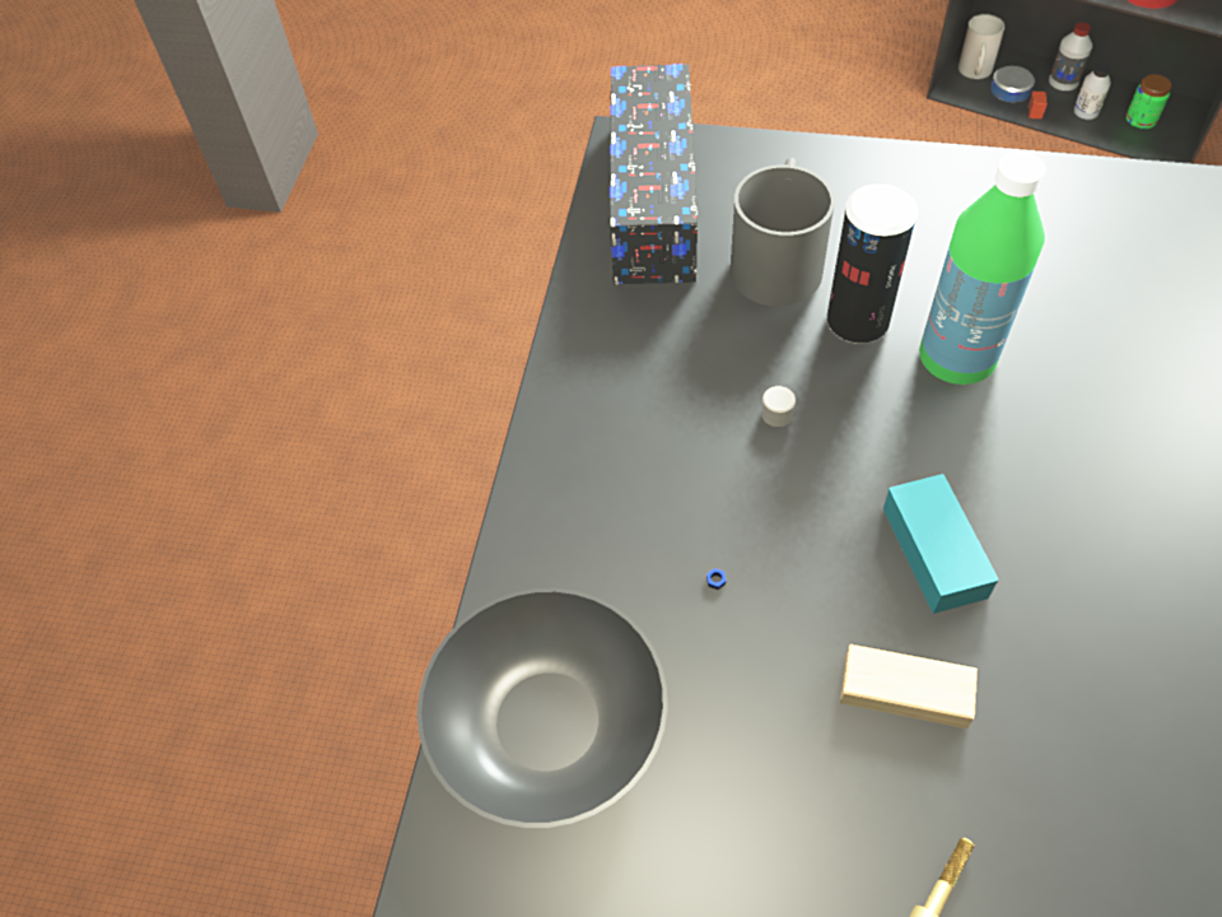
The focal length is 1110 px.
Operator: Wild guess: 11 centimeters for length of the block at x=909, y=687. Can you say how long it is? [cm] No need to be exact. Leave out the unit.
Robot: 9
